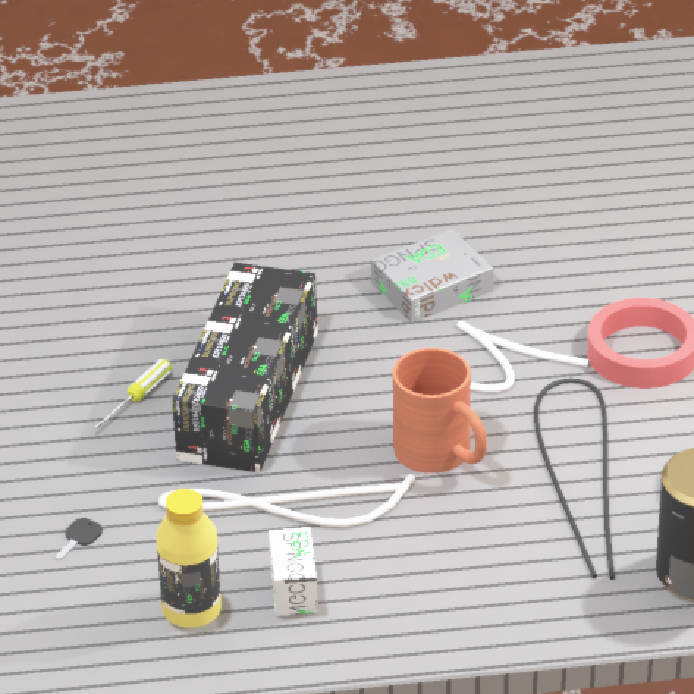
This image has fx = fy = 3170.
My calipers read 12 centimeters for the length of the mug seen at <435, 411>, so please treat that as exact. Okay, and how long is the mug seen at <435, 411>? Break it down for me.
Real size = 12.0 cm, as given
So the length is 12.0 cm.
